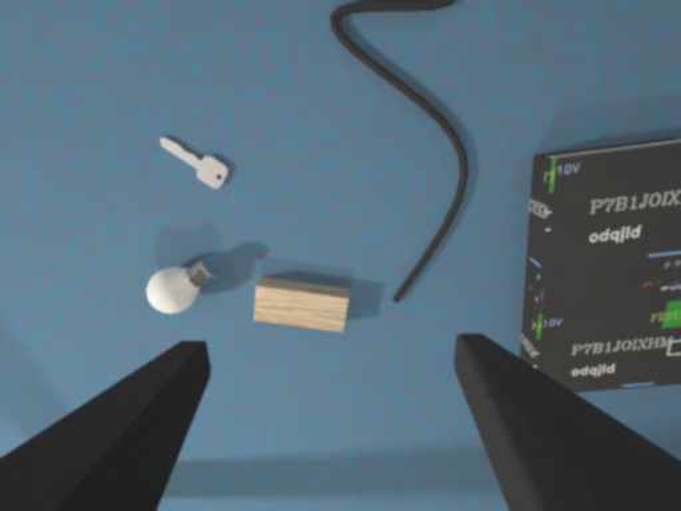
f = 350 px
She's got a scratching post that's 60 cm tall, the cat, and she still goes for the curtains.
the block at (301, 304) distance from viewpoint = 28 cm
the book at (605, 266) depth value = 26 cm
